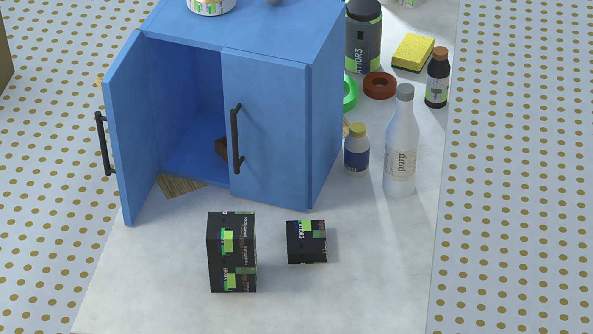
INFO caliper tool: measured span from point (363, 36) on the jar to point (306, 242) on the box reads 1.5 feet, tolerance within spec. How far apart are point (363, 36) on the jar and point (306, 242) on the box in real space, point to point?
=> 1.5 feet
